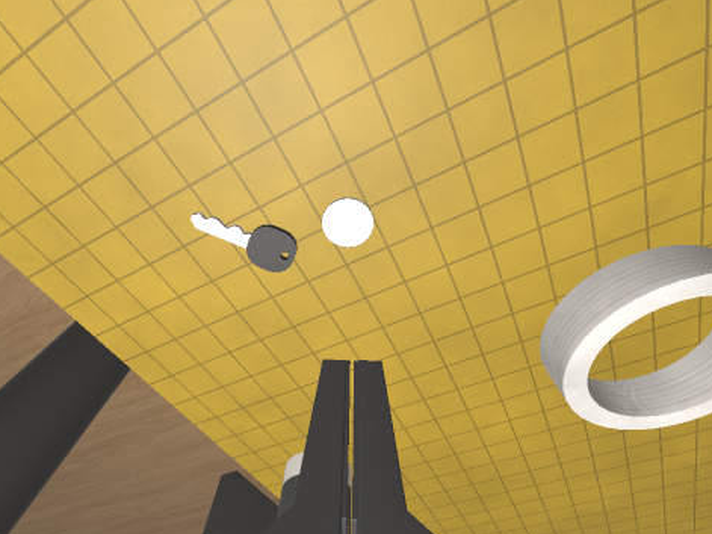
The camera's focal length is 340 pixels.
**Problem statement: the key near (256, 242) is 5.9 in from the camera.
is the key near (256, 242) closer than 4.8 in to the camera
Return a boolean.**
false

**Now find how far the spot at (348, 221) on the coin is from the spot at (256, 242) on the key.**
~1.7 in

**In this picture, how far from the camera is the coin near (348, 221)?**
~5.8 in

